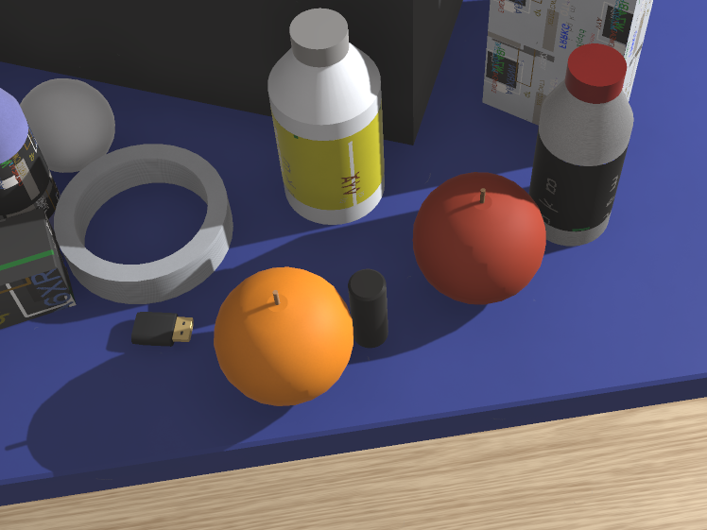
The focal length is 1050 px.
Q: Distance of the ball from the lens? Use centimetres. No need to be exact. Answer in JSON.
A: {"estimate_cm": 61}
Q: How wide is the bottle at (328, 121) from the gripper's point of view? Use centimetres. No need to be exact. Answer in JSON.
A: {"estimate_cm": 6}
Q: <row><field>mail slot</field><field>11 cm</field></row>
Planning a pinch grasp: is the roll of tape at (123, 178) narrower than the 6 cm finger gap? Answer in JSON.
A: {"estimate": false}
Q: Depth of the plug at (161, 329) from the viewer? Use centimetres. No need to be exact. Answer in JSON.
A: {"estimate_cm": 58}
